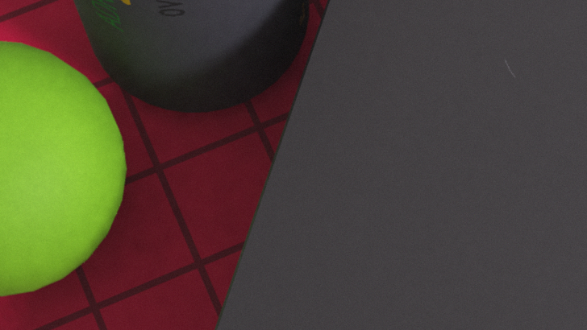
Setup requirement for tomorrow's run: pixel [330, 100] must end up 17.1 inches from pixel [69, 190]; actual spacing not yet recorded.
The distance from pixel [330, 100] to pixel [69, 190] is 3 inches.
